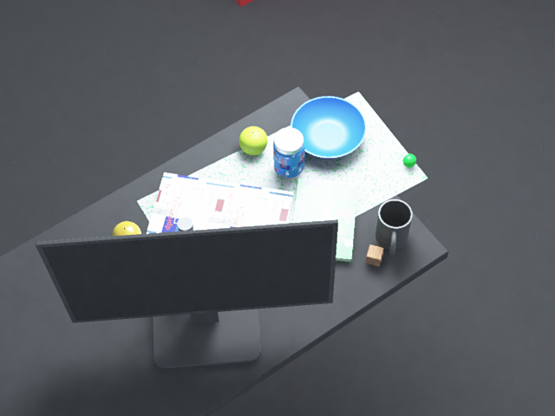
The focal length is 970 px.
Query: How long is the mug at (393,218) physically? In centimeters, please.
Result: Roughly 11 cm.
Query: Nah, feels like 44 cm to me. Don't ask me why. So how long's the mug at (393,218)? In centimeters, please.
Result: Roughly 11 cm.
